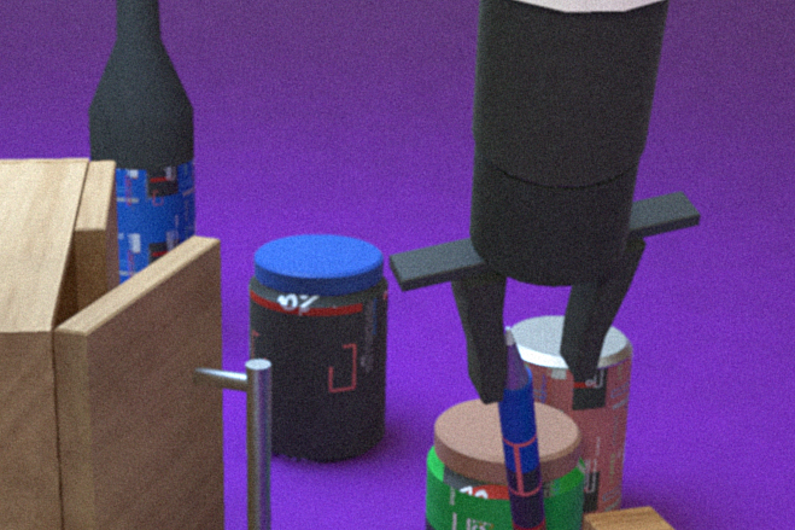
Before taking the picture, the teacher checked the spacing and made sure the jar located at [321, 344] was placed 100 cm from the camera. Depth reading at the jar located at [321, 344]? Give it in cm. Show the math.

Depth = 100.0 cm, as given
Answer: 100.0 cm
